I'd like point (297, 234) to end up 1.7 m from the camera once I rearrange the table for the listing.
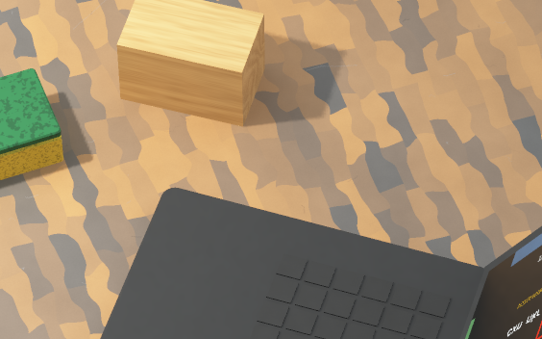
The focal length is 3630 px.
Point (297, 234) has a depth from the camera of 2.32 m.
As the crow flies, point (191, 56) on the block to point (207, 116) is 0.06 m.
